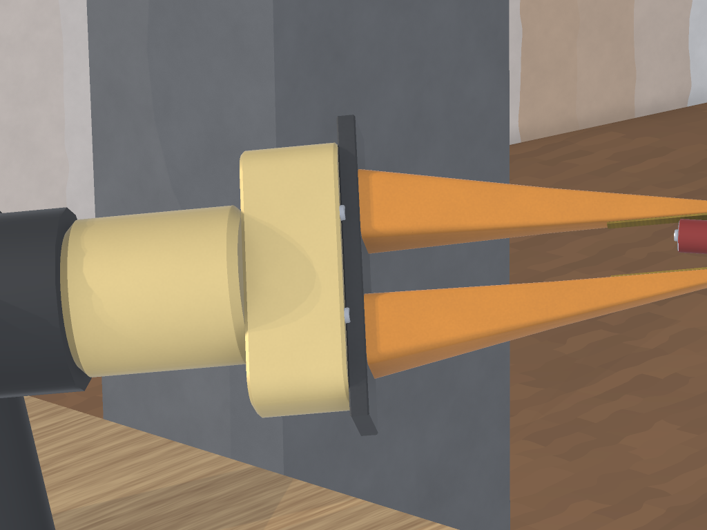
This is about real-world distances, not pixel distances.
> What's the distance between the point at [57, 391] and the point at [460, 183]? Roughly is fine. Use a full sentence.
In the real scene, the point at [57, 391] and the point at [460, 183] are separated by 6 inches, point to point.
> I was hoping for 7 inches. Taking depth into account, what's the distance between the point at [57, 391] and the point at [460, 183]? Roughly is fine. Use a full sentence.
Going straight from the point at [57, 391] to the point at [460, 183] covers 6 inches.
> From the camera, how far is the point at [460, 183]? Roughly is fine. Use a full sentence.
The point at [460, 183] is at a depth of 40 inches.
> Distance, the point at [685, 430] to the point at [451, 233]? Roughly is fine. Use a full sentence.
The point at [685, 430] and the point at [451, 233] are 133 inches apart.
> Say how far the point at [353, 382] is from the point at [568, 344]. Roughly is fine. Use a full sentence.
A string stretched from the point at [353, 382] to the point at [568, 344] would measure 147 inches.
